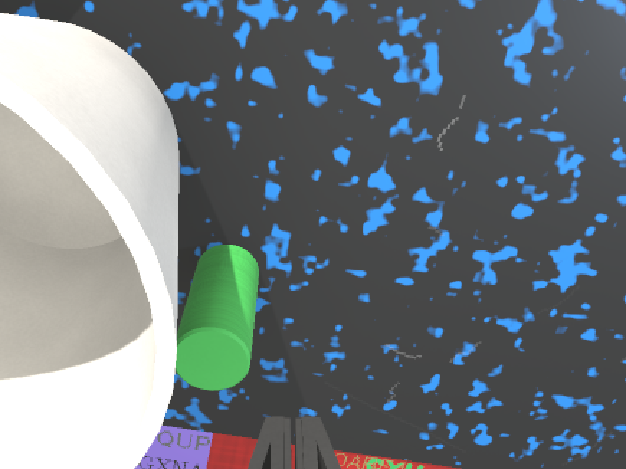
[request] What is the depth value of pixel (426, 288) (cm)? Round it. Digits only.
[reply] 18
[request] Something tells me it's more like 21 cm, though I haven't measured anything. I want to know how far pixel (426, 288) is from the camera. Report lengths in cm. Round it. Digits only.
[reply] 18
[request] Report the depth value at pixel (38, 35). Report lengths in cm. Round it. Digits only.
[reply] 10
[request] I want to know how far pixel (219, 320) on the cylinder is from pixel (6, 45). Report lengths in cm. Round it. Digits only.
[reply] 8
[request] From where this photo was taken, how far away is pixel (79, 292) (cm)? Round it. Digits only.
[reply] 15
